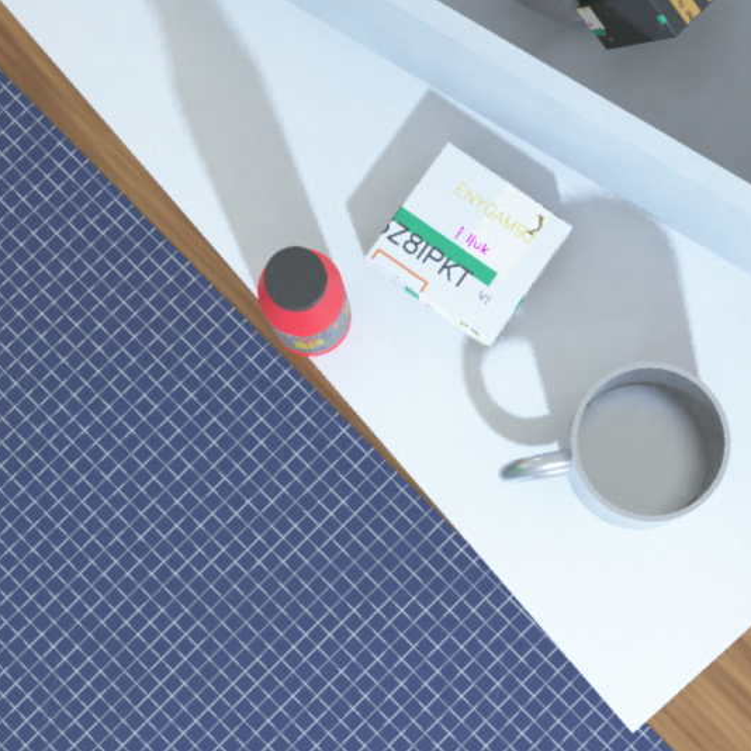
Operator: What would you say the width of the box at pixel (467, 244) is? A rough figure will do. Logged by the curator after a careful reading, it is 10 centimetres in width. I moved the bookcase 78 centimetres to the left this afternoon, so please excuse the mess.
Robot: 10 centimetres.
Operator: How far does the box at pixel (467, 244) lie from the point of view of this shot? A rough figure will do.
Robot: 144 centimetres.
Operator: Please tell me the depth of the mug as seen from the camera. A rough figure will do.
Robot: 144 centimetres.
